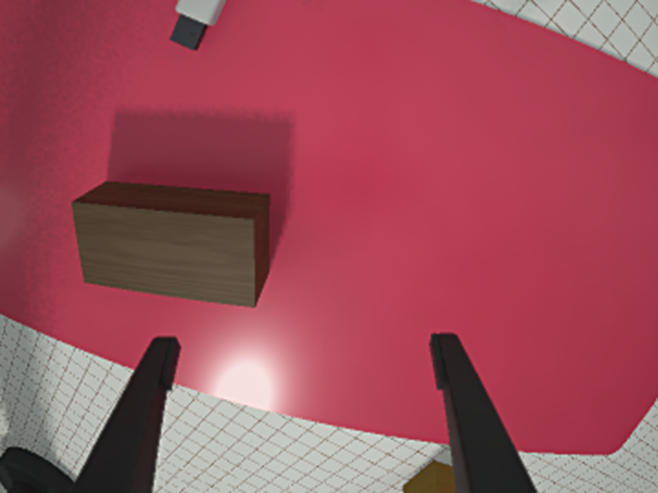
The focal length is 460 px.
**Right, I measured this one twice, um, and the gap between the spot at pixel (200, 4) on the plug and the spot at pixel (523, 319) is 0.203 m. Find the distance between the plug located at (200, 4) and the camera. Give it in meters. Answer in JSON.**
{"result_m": 0.153}

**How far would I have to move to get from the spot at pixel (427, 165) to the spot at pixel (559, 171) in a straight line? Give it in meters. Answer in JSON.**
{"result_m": 0.06}

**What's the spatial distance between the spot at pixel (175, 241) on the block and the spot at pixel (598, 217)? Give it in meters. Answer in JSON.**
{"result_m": 0.185}

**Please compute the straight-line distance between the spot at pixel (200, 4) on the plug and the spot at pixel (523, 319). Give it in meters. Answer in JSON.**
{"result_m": 0.203}

